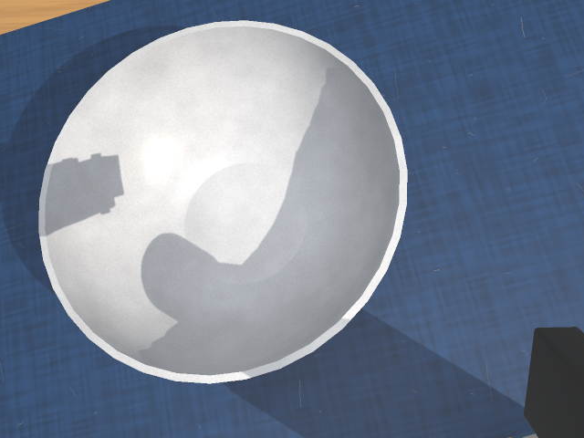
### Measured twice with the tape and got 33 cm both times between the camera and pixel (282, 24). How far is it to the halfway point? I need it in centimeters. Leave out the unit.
16.5

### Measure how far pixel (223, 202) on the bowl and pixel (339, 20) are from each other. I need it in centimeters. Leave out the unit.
12

